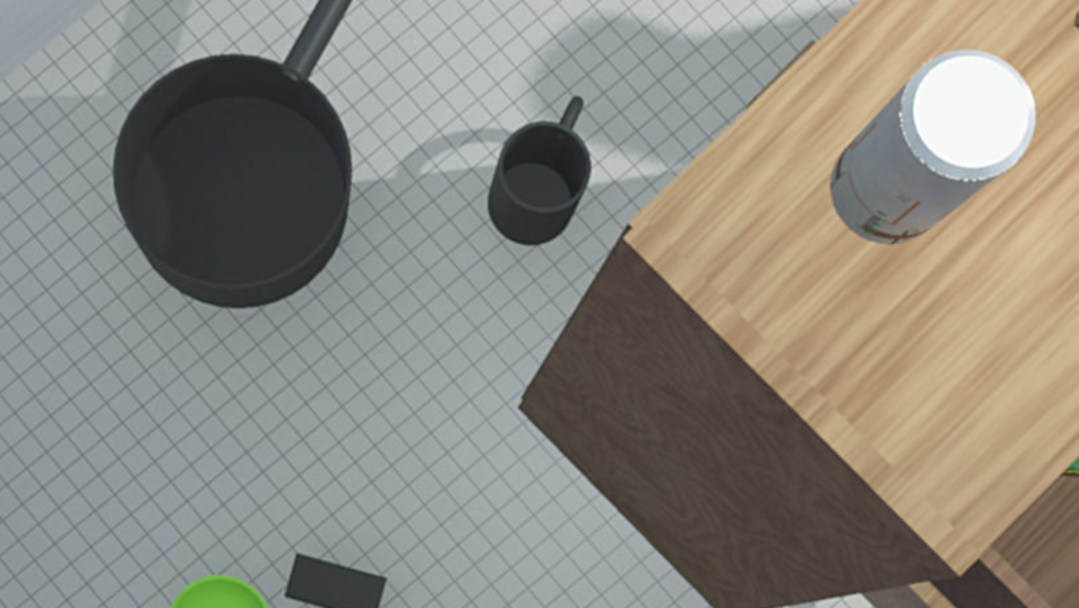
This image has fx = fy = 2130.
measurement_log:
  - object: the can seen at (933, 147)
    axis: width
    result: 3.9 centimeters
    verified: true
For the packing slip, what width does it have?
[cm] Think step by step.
Physical size ≈ 3.9 cm (from the question)
There's nothing to calculate: the width is 3.9 cm.
